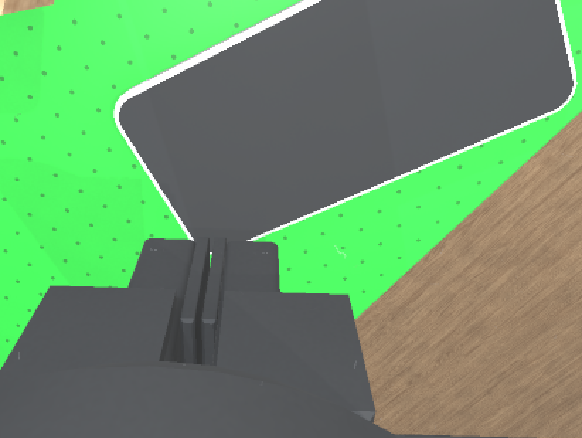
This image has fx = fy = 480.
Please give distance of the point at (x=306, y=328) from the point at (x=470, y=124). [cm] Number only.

11.4

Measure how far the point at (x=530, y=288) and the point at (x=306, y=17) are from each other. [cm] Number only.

114.7

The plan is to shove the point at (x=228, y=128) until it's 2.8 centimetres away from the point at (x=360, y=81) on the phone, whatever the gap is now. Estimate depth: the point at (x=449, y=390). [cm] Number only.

128.1

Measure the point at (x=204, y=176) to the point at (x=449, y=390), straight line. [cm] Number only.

127.3

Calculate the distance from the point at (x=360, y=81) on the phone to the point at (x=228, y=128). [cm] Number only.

4.5

